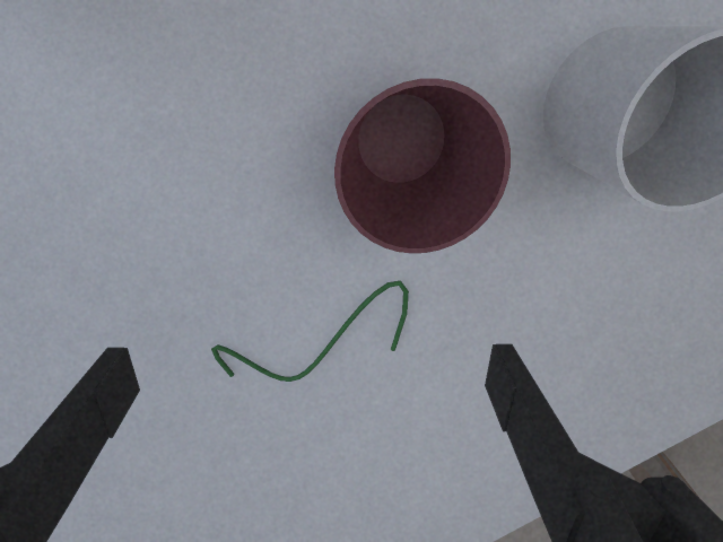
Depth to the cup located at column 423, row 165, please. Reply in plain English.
That's 11.6 inches.
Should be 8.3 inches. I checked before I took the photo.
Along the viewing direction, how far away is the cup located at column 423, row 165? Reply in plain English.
Based on your figure, 8.3 inches.
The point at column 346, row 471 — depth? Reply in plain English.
12.7 inches.
